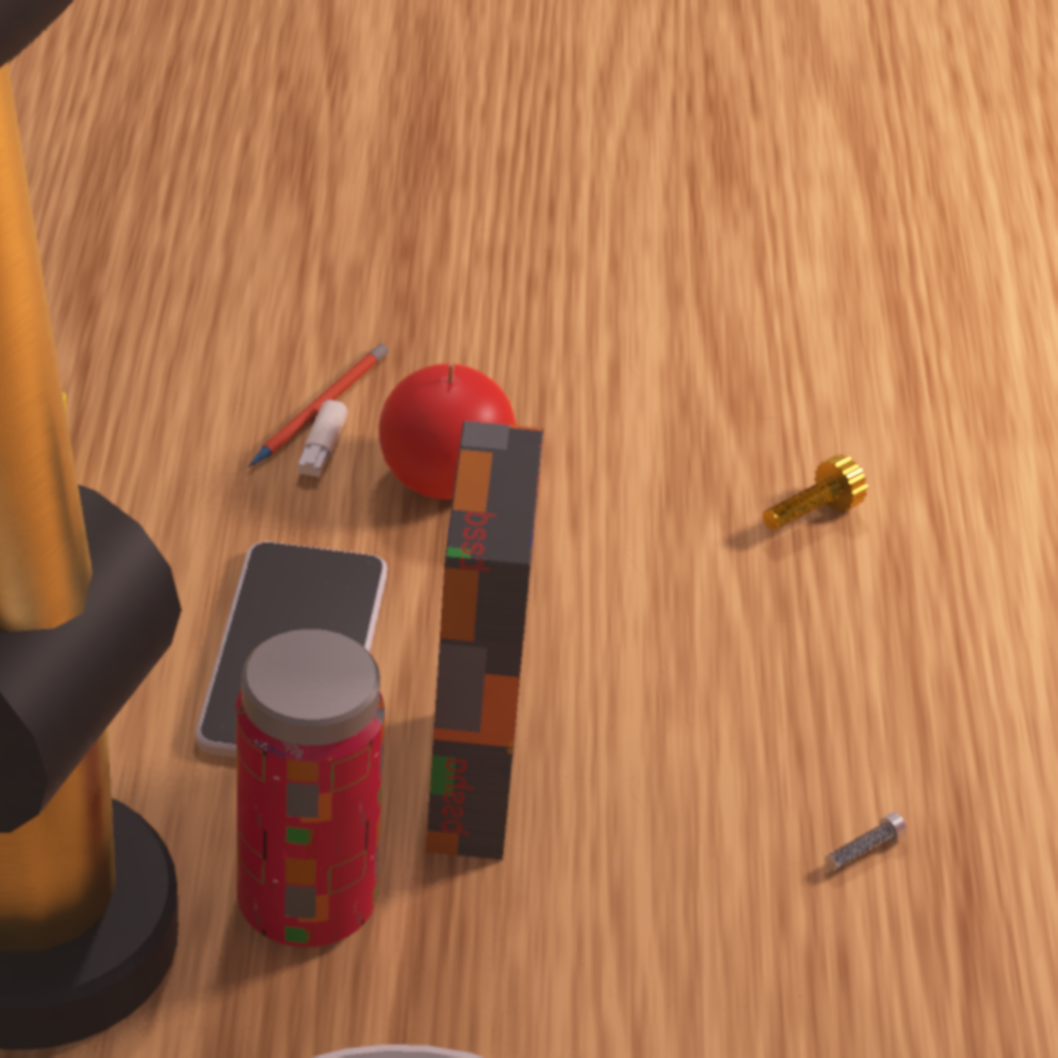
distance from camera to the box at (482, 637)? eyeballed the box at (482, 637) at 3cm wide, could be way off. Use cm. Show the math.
True span ~ 3.5 cm
Edge pixels: (440, 636), (522, 643)
Span in the image = sqrt((522 - 440)**2 + (643 - 636)**2) = 82 px
Focal length ~ 2680 px
Distance = focal length * true span / span in the image = 2680 * 3.5 / 82 = 114.4 cm
